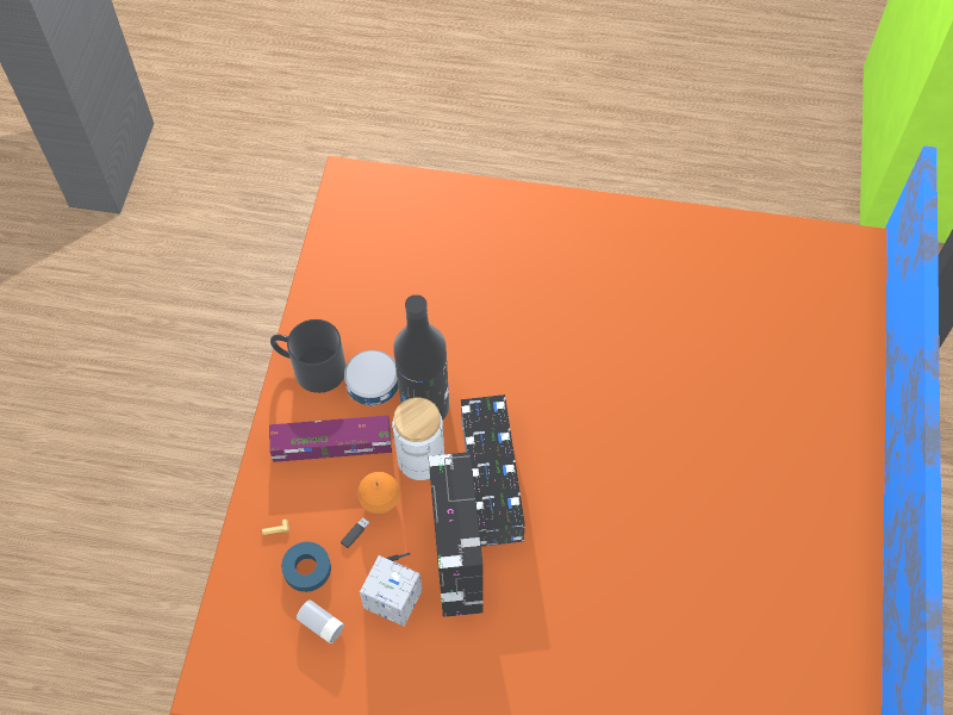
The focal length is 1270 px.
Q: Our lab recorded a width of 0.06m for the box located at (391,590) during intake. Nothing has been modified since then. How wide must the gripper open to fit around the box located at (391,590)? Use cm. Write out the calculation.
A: Real size = 6.0 cm (from the question)
There's nothing to calculate: the width is 6.0 cm.
